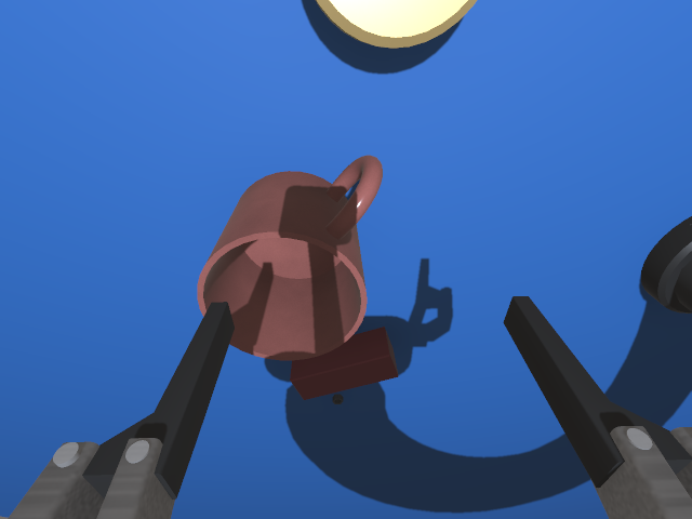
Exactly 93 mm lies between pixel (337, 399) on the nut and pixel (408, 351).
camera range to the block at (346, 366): 271 mm
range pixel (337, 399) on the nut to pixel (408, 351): 93 mm
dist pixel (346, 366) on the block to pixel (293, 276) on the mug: 84 mm
